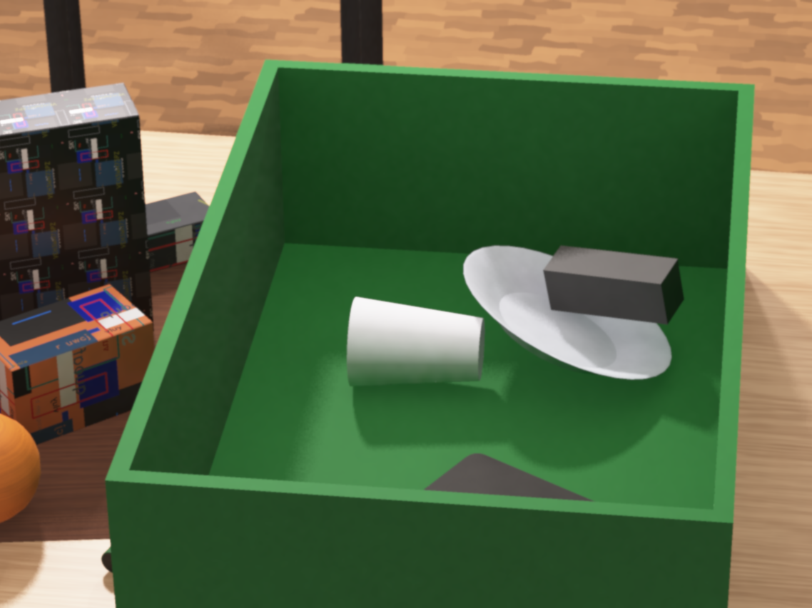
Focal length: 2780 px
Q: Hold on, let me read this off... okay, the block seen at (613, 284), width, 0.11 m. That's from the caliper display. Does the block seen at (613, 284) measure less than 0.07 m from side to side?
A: no
